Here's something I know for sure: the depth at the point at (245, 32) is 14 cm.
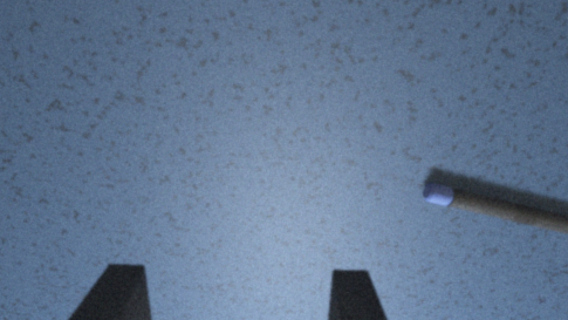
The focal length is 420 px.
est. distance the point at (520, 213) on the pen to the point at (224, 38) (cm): 14.6
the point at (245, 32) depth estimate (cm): 14
